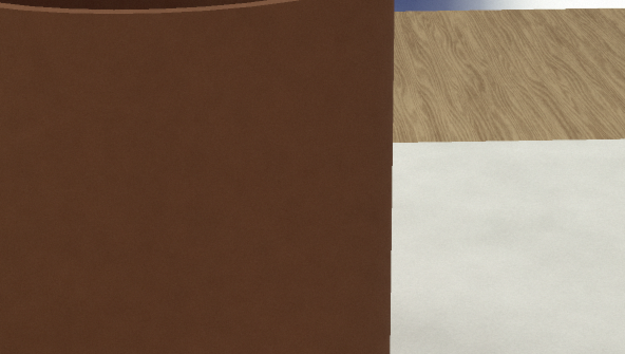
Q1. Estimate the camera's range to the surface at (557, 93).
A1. Roughly 3808 millimeters.

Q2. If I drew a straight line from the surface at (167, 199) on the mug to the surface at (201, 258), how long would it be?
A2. approx 12 millimeters

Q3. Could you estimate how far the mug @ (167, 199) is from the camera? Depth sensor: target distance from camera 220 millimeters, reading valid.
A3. 220 millimeters.

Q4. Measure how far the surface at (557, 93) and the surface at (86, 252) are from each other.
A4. Straight line: 3716 millimeters.

